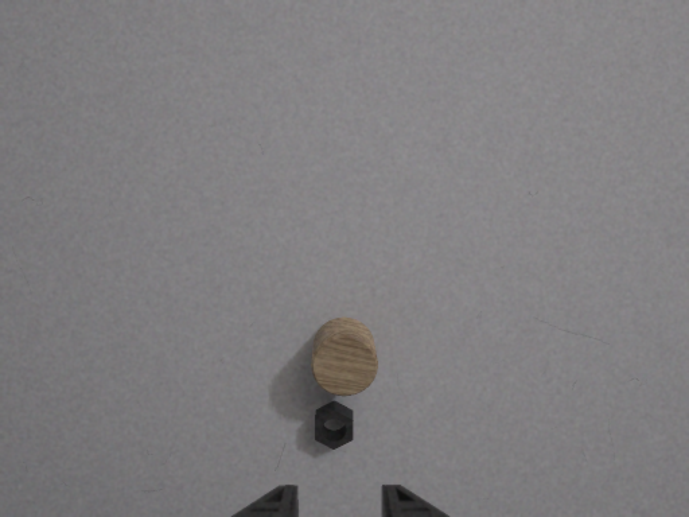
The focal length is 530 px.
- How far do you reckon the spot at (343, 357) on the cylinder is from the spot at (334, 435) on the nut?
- about 5.6 cm
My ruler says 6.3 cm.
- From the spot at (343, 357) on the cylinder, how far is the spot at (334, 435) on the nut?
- 6.3 cm
